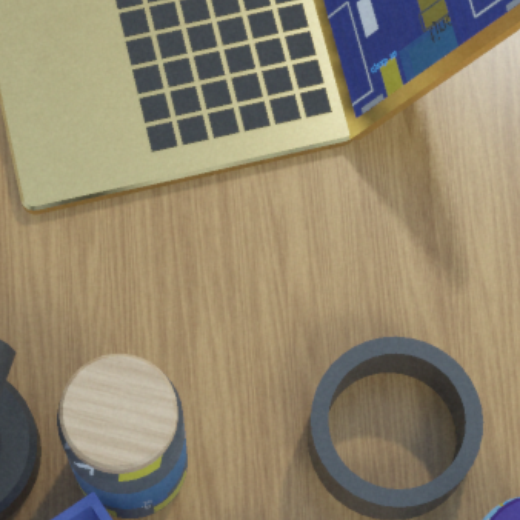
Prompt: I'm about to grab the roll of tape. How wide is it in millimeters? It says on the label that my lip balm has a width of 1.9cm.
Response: The span of the roll of tape from edge to edge is 96 mm.

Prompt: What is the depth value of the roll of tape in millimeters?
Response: The depth of the roll of tape is 1115 mm.

